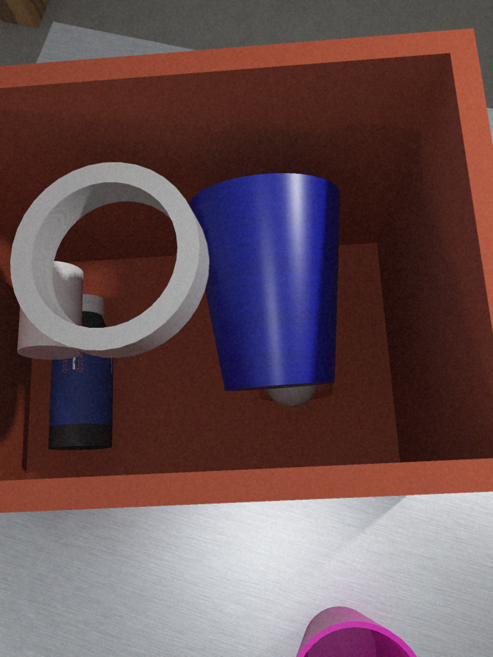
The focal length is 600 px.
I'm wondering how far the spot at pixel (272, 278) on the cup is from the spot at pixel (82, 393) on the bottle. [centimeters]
18.7
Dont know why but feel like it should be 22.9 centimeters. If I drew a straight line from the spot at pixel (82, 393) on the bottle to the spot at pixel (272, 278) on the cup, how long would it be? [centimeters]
18.7
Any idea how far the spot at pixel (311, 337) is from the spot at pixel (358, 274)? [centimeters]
18.3
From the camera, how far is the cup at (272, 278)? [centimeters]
29.8
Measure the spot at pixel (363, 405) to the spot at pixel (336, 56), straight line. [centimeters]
25.5
